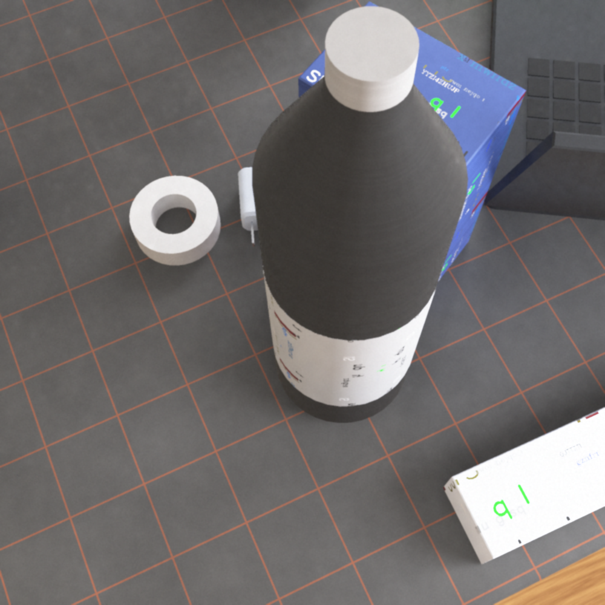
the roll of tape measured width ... 6 centimetres
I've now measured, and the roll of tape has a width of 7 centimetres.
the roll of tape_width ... 7 centimetres
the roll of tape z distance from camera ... 68 centimetres
